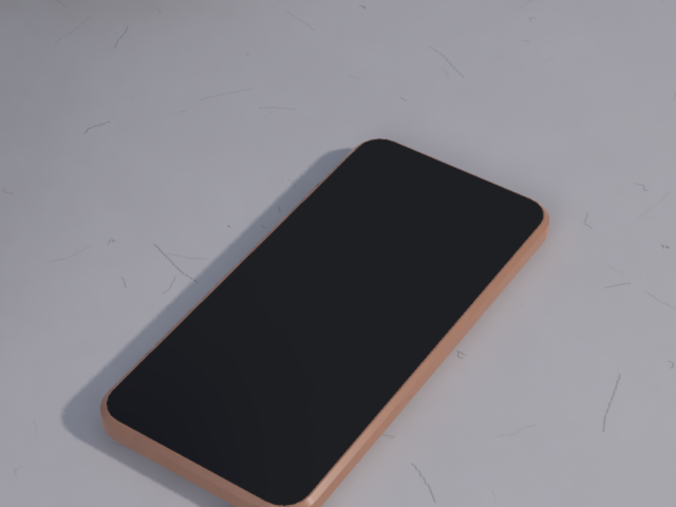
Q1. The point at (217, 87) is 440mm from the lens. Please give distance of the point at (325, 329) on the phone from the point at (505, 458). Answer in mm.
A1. Approximately 49mm

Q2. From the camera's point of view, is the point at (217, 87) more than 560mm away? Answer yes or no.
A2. No

